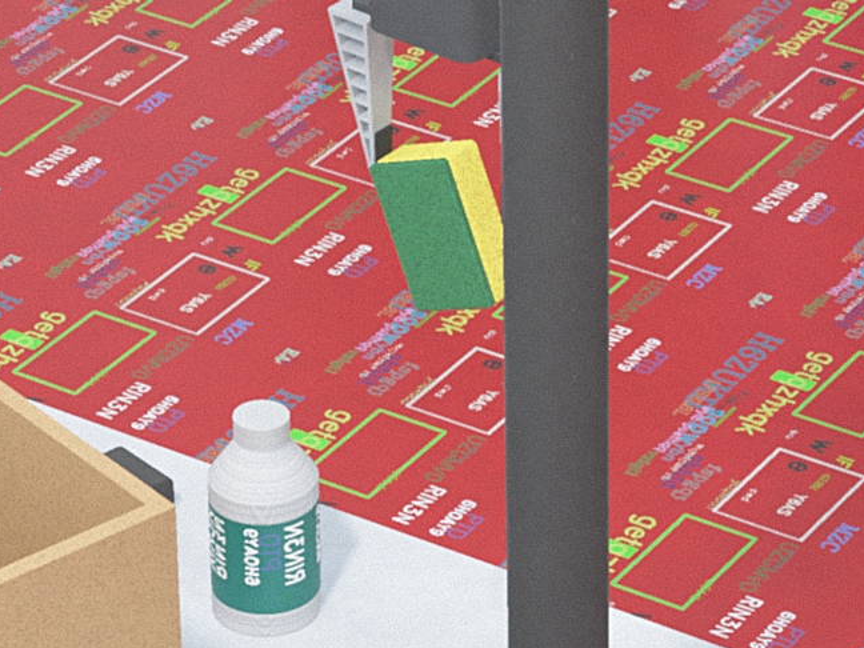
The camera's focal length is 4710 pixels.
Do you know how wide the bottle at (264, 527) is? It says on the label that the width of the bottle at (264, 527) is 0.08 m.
0.08 m
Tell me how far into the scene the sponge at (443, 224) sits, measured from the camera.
3.41 m
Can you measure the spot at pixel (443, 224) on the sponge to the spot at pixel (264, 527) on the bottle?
0.25 m
